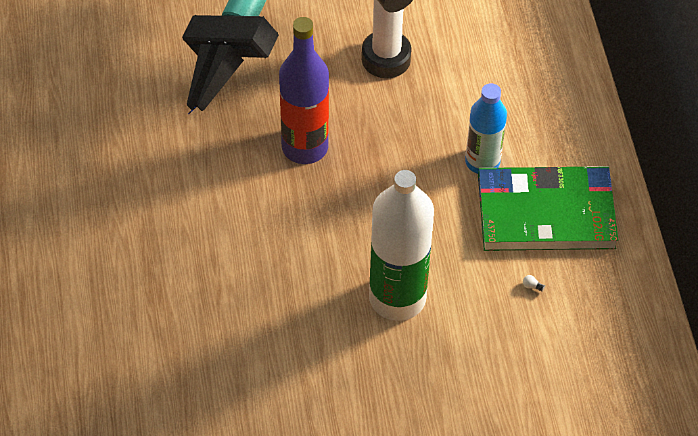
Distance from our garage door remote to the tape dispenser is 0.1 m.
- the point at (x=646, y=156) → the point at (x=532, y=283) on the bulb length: 0.68 m.
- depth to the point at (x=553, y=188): 2.81 m.
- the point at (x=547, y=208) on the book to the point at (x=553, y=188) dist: 0.04 m.
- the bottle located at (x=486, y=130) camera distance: 2.76 m.
